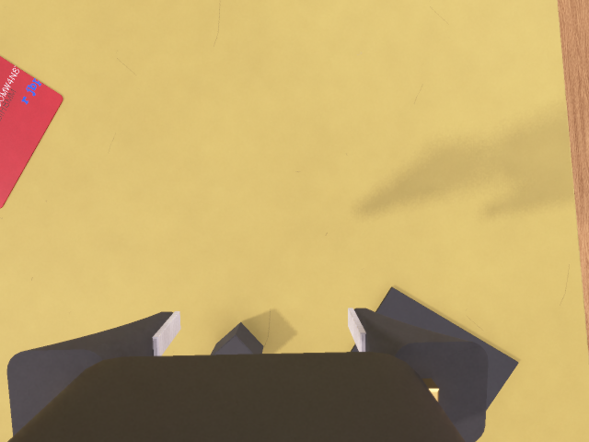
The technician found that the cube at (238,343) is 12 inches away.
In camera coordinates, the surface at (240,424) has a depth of 3.3 inches.
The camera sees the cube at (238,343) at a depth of 12 inches.
